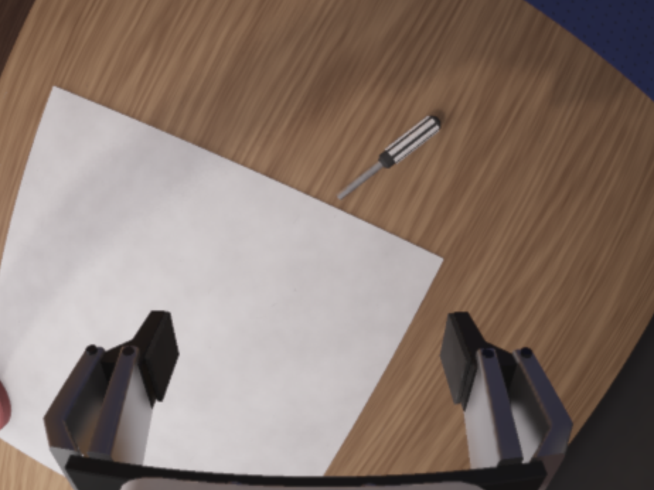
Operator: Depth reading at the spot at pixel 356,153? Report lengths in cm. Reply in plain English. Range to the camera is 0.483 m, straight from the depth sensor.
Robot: The depth is 48.3 cm.
